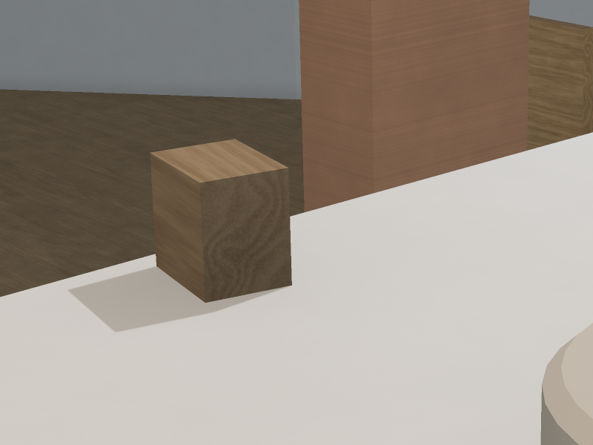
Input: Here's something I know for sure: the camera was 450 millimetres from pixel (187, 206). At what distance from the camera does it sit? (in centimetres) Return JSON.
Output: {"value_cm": 45}
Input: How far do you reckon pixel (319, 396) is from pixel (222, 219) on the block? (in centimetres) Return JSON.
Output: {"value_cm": 7.1}
